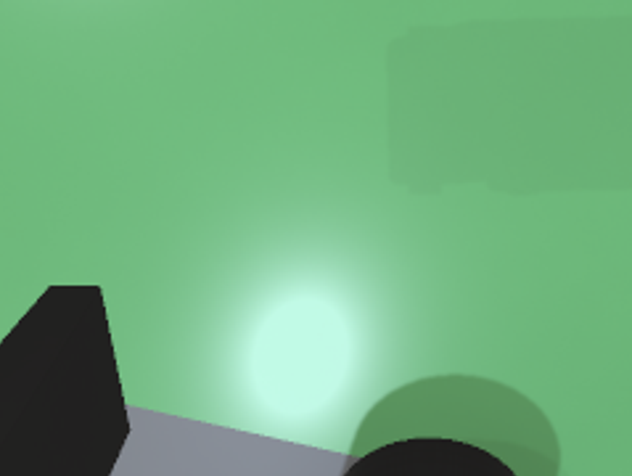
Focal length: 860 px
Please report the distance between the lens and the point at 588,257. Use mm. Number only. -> 147
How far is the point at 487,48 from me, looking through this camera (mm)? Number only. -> 133
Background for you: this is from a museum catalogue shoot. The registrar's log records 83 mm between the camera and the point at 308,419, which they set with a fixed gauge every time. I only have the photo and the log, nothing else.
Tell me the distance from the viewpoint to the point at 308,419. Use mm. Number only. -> 83
